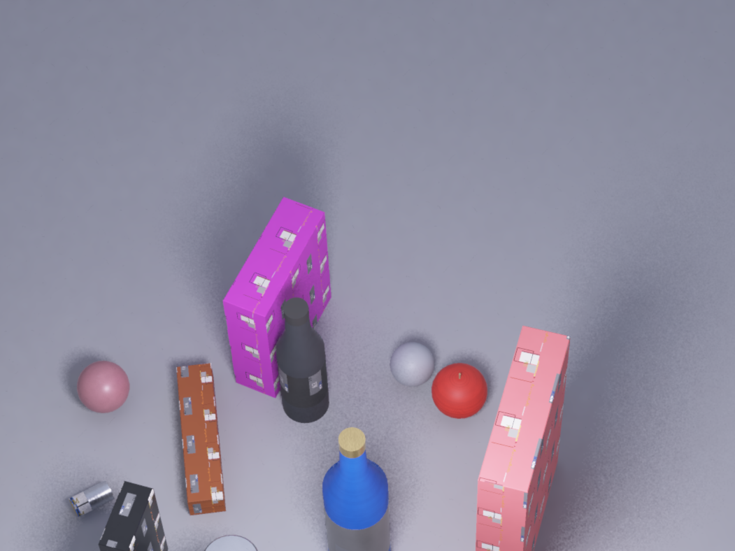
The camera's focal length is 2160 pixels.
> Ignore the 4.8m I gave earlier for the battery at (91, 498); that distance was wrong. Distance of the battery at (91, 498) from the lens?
2.66m
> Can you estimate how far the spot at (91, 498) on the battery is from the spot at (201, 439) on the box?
0.15m
